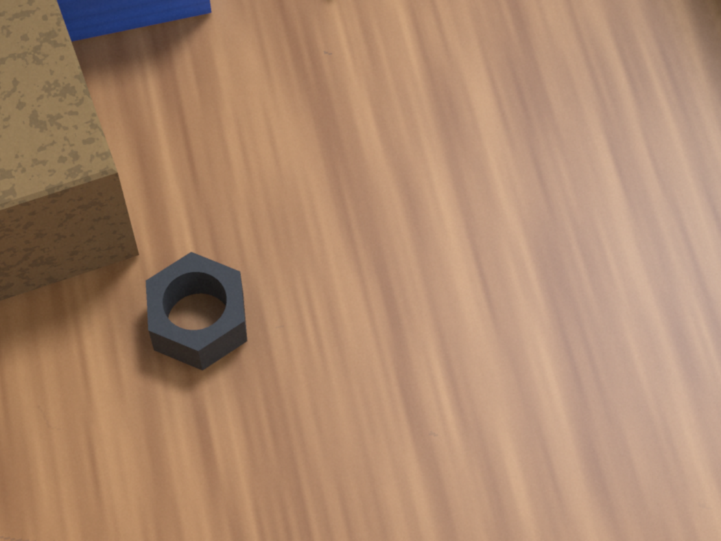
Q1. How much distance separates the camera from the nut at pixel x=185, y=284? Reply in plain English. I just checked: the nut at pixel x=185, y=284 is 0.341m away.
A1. The scene depth at the nut at pixel x=185, y=284 is 0.341m.

